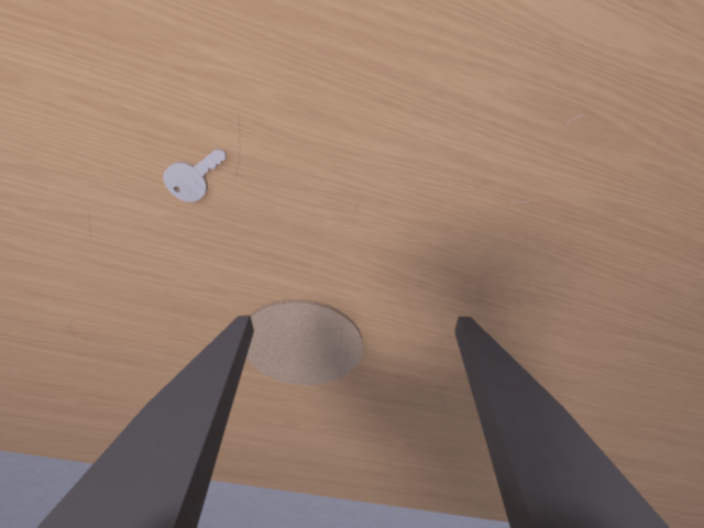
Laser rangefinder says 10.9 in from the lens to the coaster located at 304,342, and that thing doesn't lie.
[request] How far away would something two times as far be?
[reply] 21.8 in
